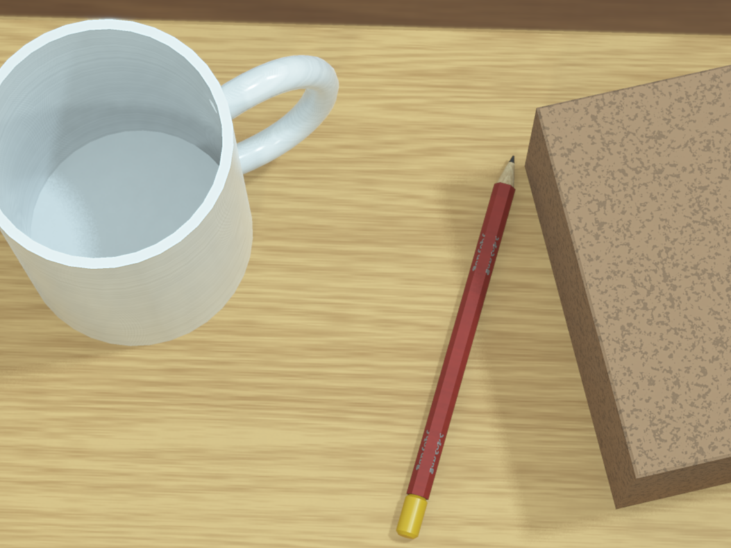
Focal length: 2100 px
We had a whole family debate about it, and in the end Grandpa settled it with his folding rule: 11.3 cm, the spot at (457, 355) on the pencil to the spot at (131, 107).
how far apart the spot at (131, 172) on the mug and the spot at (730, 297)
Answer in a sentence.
I get 17.3 cm.
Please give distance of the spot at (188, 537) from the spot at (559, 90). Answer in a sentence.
It comes to 16.6 cm.
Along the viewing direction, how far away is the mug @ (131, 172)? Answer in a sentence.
That's 59.5 cm.
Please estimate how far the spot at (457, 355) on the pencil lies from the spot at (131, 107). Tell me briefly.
Straight line: 11.3 cm.
